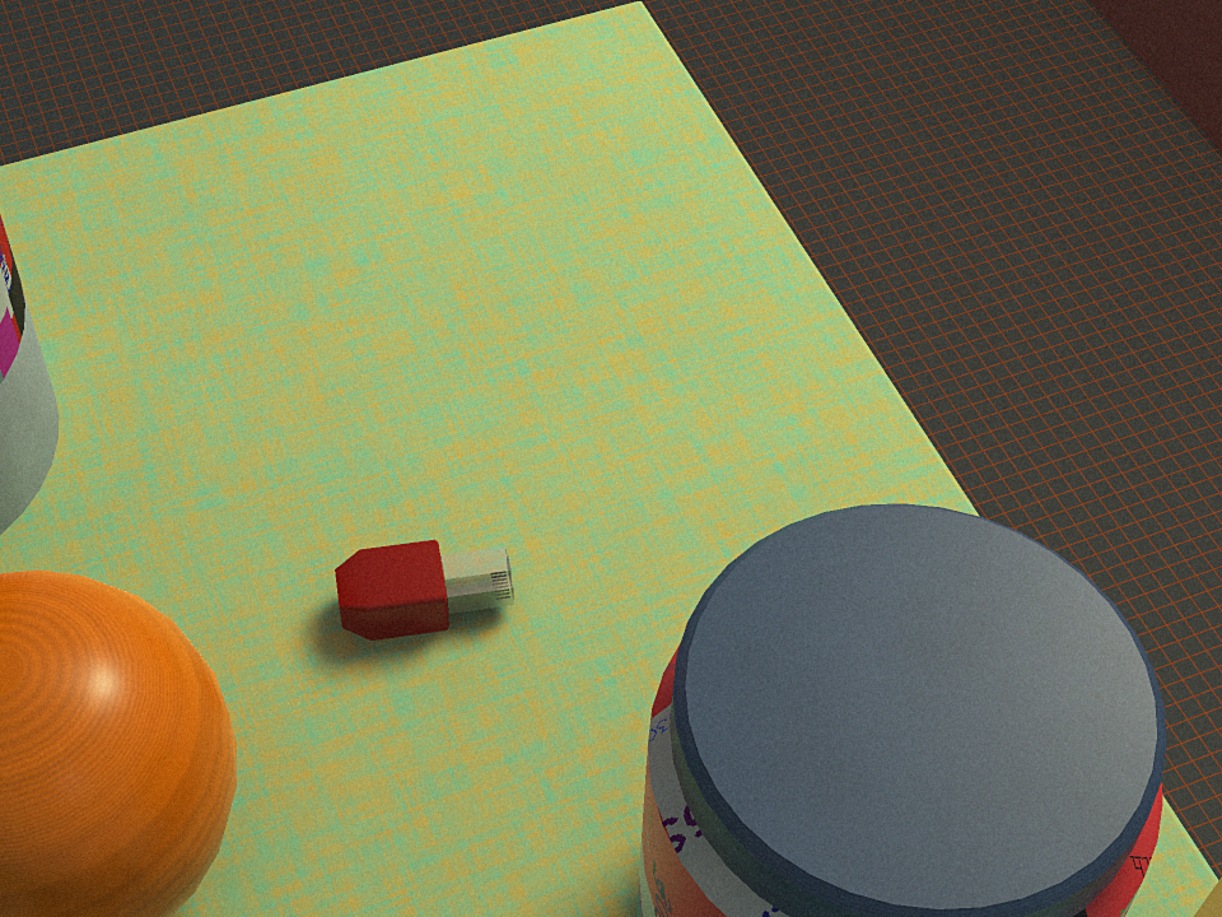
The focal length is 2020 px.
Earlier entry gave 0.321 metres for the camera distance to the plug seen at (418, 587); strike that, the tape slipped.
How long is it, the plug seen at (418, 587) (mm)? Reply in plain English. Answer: I make the plug seen at (418, 587) about 38 mm.
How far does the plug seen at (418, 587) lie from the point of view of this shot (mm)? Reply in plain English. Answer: That's 446 mm.
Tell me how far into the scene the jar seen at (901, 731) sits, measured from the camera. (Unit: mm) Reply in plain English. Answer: 328 mm.
